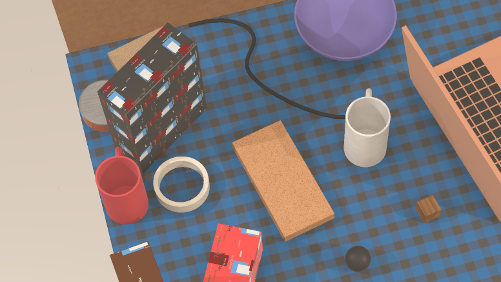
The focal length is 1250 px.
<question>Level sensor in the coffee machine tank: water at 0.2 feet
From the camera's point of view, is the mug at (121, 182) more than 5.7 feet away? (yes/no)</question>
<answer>Yes.</answer>
